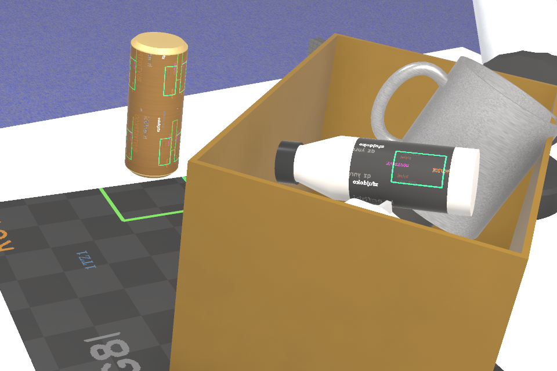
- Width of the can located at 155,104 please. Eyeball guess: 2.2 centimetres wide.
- 5.2 centimetres
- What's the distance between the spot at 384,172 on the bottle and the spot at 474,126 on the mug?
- 8.6 centimetres
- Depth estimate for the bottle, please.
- 55.8 centimetres
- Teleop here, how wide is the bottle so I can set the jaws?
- 4.4 centimetres
